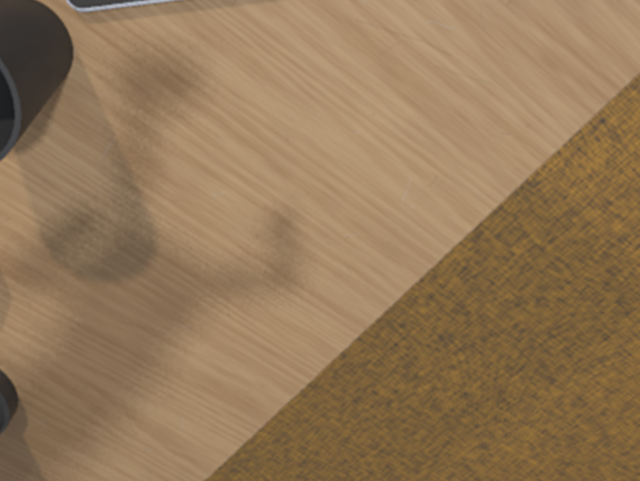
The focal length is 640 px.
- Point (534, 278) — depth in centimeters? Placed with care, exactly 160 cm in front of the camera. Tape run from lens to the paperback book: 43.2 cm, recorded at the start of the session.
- 160 centimetres
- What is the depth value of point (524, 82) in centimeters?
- 48.1 centimetres
